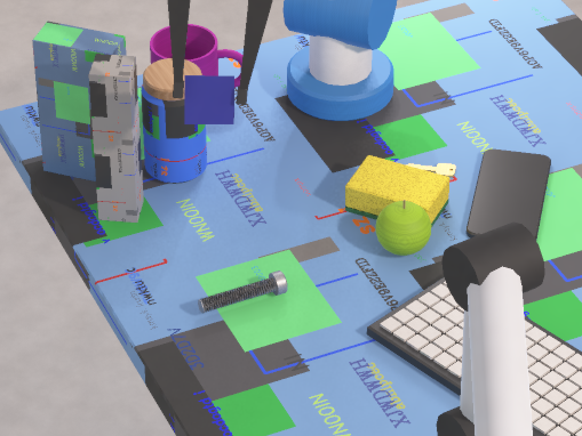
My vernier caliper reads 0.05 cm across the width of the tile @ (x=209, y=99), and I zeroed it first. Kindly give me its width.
Roughly 0.05 meters. The 0.05 cm figure must have the wrong number or unit.
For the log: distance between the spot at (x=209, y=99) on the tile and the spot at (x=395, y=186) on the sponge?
About 0.29 meters.
